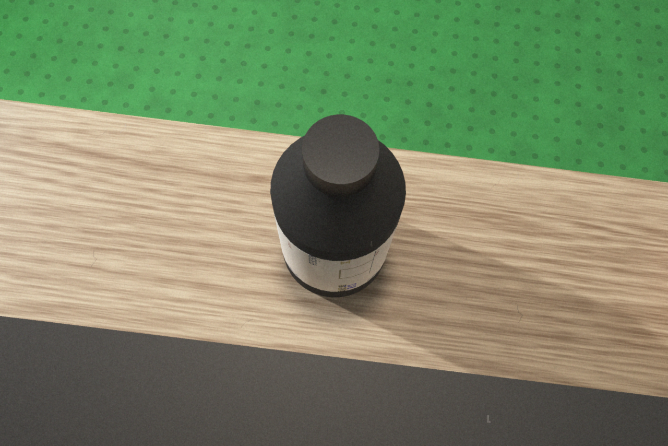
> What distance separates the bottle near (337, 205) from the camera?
10 inches
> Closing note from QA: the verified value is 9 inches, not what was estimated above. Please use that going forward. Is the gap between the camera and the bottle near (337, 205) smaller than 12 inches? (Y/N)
Y
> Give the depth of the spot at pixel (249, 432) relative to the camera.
4 inches
